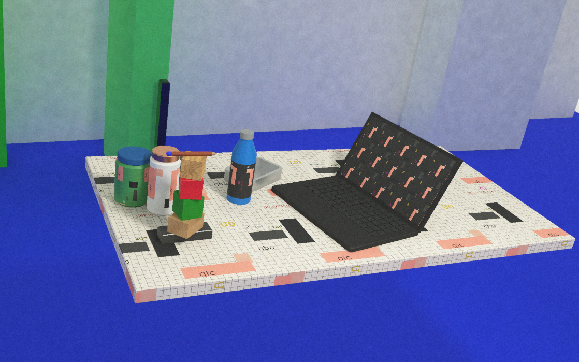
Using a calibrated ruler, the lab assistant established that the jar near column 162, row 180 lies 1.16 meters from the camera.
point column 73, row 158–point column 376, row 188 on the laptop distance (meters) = 2.06
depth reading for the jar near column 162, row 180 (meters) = 1.16
